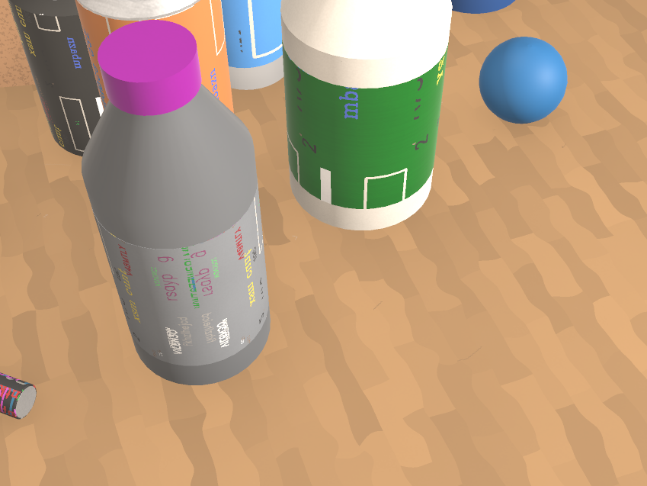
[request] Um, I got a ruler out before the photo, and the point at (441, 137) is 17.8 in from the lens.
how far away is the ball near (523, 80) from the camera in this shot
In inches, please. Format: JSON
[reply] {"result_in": 16.8}
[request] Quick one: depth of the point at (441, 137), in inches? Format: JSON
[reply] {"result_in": 17.8}
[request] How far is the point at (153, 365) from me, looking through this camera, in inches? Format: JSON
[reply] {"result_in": 14.2}
